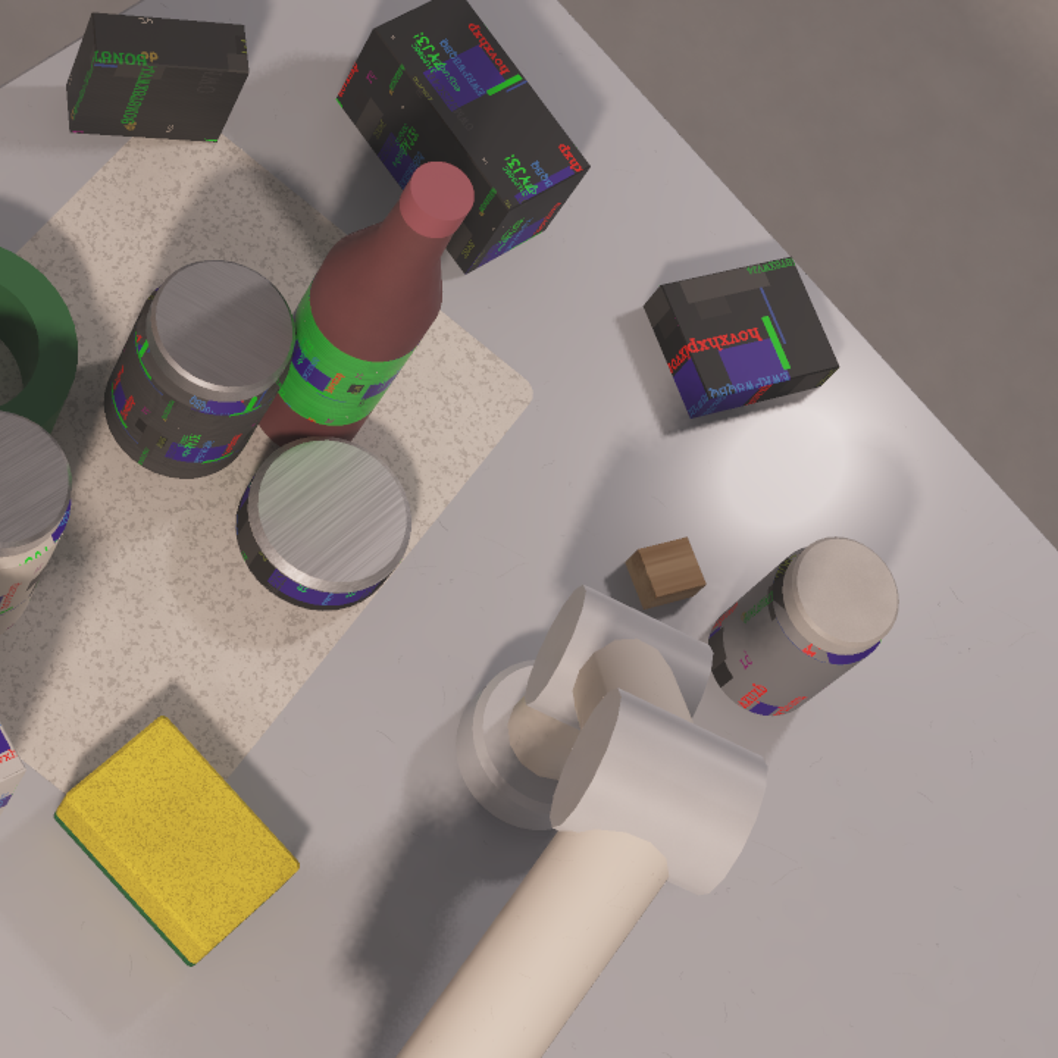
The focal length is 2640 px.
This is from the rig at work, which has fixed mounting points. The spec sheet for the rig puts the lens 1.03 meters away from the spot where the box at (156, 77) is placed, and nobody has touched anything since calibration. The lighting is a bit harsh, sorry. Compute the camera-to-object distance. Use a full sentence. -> The box at (156, 77) is at a depth of 1.03 meters.
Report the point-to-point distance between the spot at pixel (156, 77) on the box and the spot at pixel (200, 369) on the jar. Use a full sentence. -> A string stretched from the spot at pixel (156, 77) on the box to the spot at pixel (200, 369) on the jar would measure 0.15 meters.
